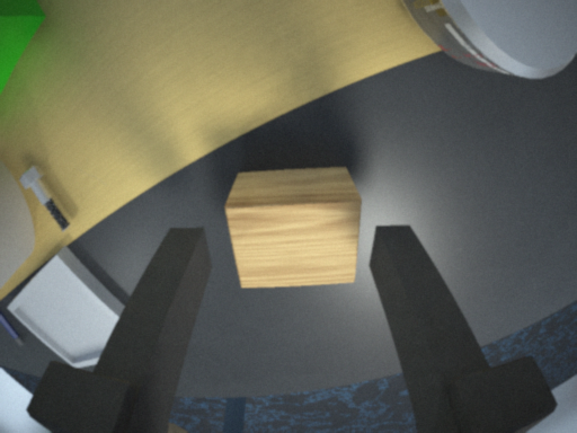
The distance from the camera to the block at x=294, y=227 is 10 cm.
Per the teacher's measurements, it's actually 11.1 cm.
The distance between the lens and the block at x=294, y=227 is 11.1 cm.
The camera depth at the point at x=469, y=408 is 4.2 cm.
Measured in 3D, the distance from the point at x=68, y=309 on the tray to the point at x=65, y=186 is 12.9 cm.
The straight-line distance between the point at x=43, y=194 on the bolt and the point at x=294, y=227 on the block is 15.4 cm.
